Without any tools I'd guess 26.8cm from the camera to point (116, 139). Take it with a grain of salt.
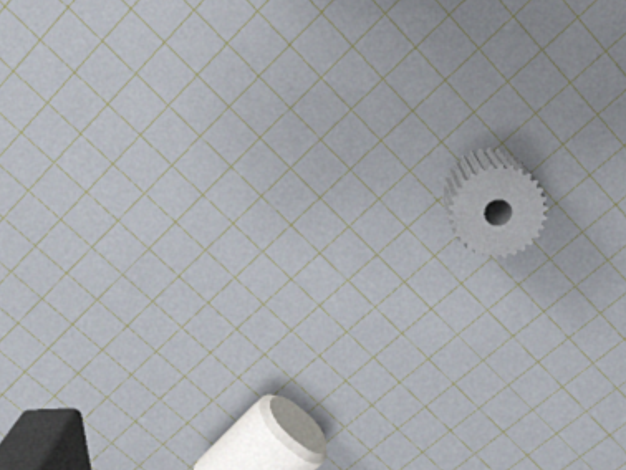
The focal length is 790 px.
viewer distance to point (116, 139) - 23.4cm.
